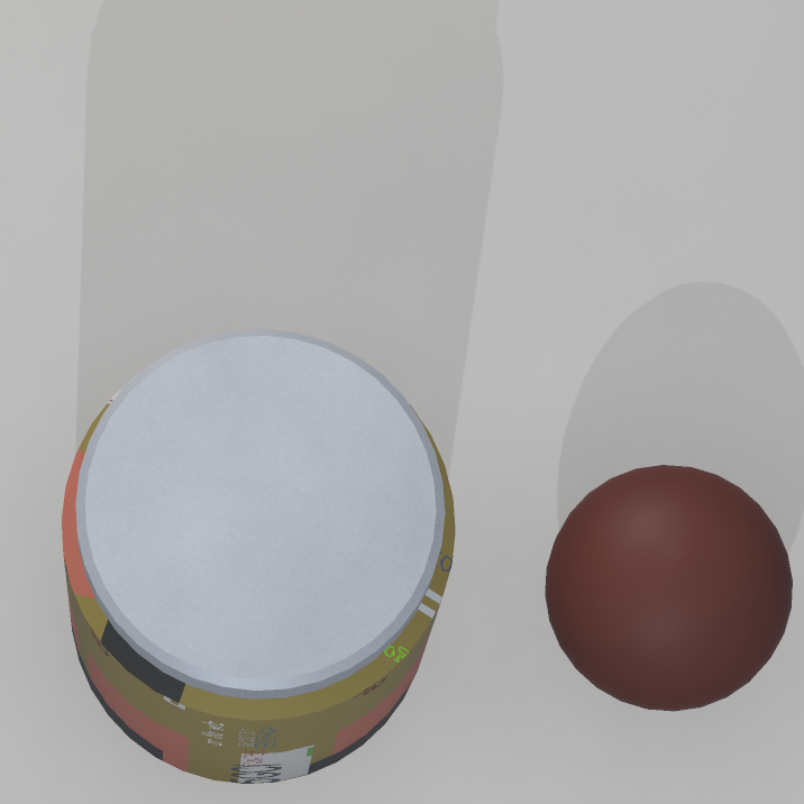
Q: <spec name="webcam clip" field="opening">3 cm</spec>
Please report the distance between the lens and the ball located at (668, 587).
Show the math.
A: Physical size: about 5.6 cm
Edge pixels: (581, 500), (755, 674)
Size in the image = sqrt((755 - 581)^2 + (674 - 500)^2) = 246 px
Focal length: about 4320 px
Distance = focal length * physical size / size in the image = 4320 * 5.6 / 246 = 98.3 cm
